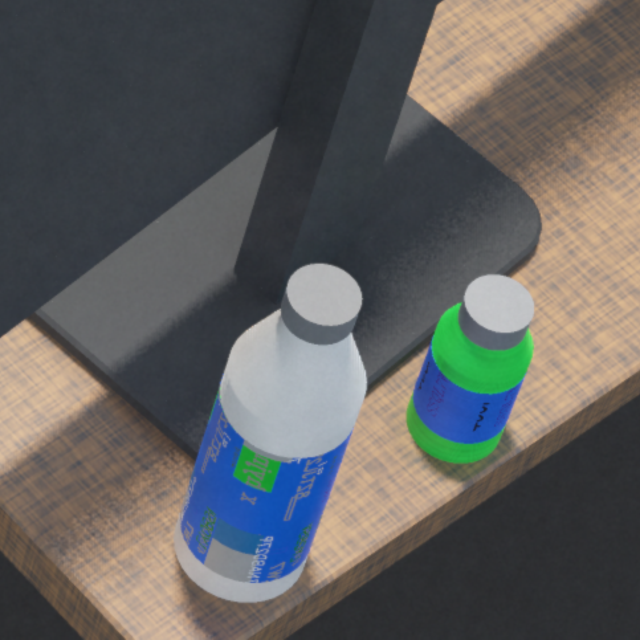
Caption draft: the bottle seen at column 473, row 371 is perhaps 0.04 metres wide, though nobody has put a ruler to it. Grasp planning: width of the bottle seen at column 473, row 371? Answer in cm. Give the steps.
Depth ≈ 200.3 cm
Opposite edges: (428, 351), (520, 386)
Apparent span = √((520 − 428)² + (386 − 351)²) = 98 px
Focal length ≈ 4750 px
Physical span = depth × apparent span / focal length = 200.3 × 98 / 4750 = 4.1 cm
